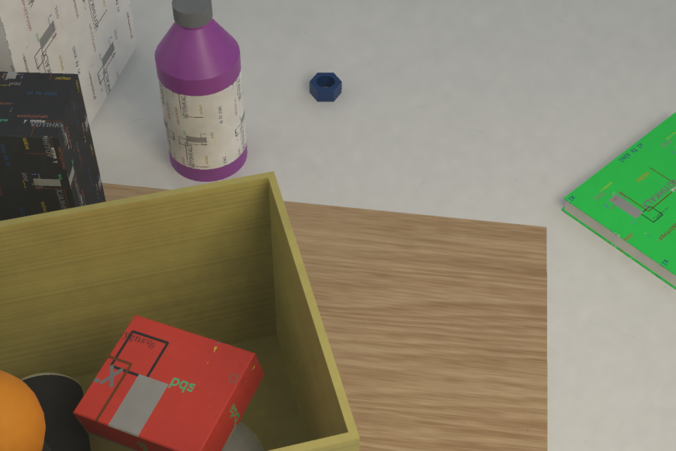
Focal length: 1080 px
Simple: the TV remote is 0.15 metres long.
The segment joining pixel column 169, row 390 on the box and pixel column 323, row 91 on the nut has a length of 0.41 metres.
